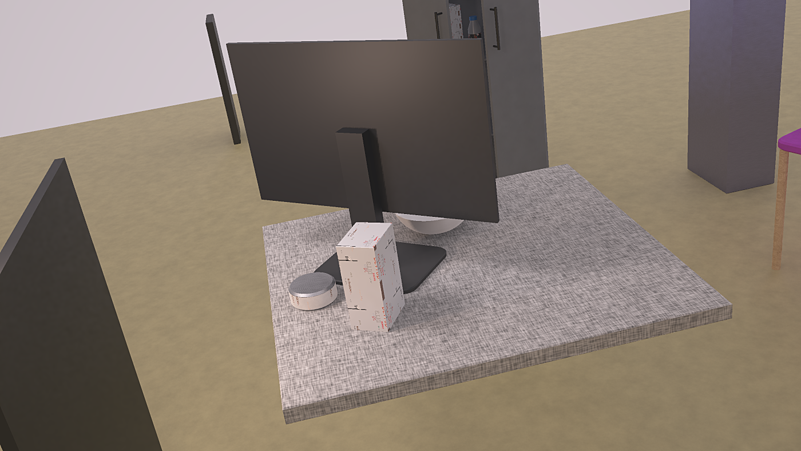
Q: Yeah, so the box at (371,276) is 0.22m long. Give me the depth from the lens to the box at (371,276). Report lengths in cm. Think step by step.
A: True size ~ 22.0 cm (your figure)
Edge pixels: (362, 222), (379, 331)
Apparent size = sqrt((379 - 362)**2 + (331 - 222)**2) = 110 px
Focal length ~ 810 px
Distance = focal length * true size / apparent size = 810 * 22.0 / 110 = 162.0 cm
